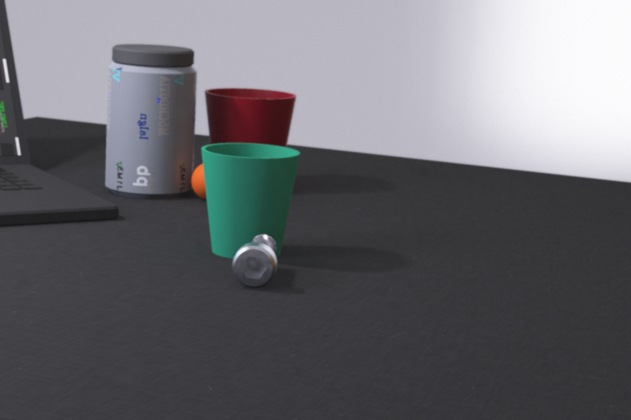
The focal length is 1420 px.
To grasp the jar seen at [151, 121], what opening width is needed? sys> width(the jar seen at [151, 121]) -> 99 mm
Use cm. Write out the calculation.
Physical span = 9.9 cm, as given
There's nothing to calculate: the width is 9.9 cm.
